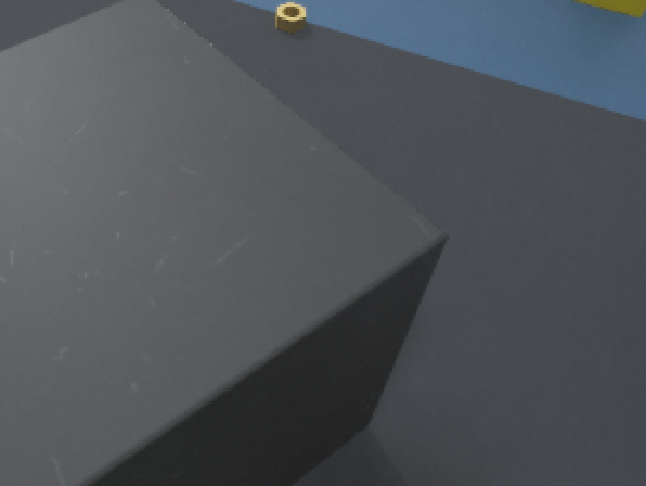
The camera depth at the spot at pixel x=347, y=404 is 8 inches.
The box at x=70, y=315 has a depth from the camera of 5.5 inches.
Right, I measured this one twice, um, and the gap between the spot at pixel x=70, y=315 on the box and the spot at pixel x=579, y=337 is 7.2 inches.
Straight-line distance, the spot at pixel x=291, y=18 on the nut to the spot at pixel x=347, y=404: 8.1 inches.
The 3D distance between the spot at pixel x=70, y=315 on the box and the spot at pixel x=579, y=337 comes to 7.2 inches.
